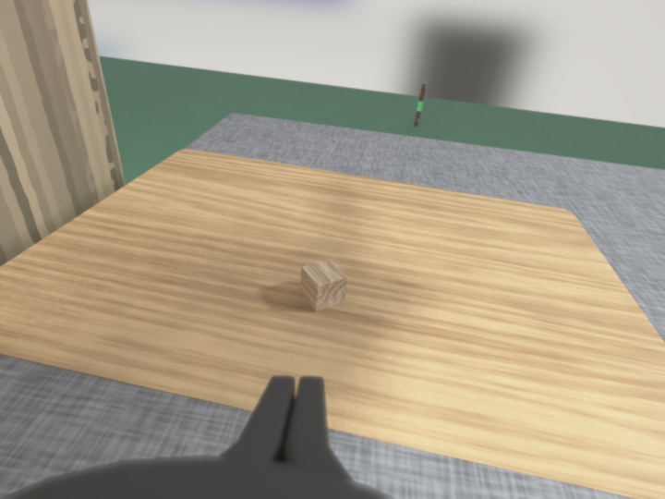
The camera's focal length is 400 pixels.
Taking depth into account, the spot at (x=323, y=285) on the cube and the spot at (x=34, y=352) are 20.1 centimeters apart.
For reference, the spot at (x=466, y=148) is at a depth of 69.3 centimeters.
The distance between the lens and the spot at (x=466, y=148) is 69.3 centimeters.
